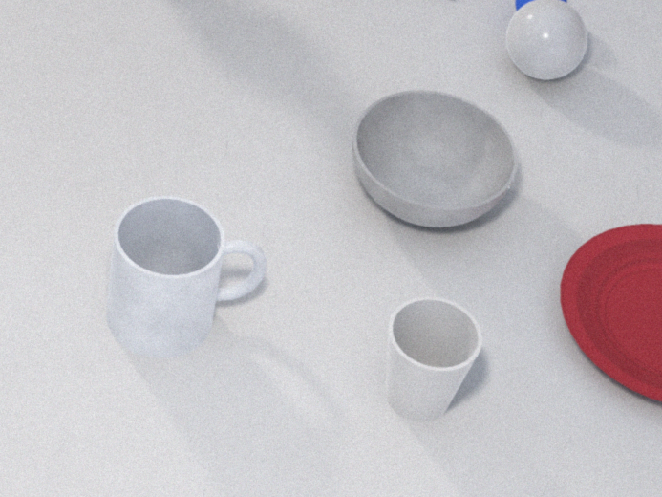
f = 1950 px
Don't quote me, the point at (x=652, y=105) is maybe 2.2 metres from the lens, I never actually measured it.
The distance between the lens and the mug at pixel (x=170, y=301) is 1.42 metres.
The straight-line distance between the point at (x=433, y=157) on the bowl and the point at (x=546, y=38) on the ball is 0.15 metres.
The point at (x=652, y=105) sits 1.74 metres from the camera.
